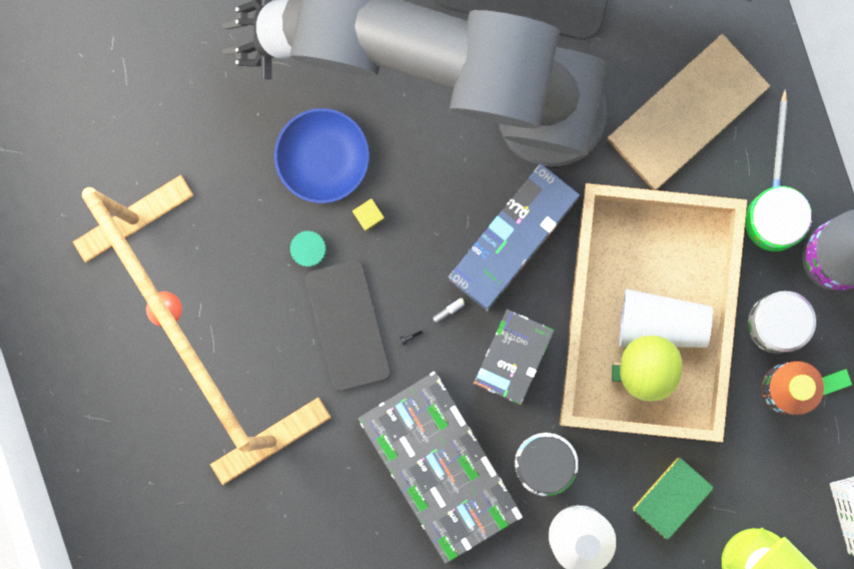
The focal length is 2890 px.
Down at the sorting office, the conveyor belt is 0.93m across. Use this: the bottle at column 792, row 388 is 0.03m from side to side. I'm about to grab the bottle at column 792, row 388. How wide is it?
0.03m
